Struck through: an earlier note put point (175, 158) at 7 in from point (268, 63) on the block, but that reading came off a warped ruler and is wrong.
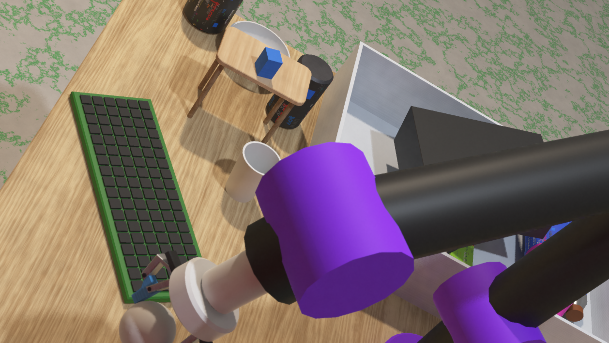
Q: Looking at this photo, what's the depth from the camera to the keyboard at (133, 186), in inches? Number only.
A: 55
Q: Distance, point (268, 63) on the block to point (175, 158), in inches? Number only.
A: 8
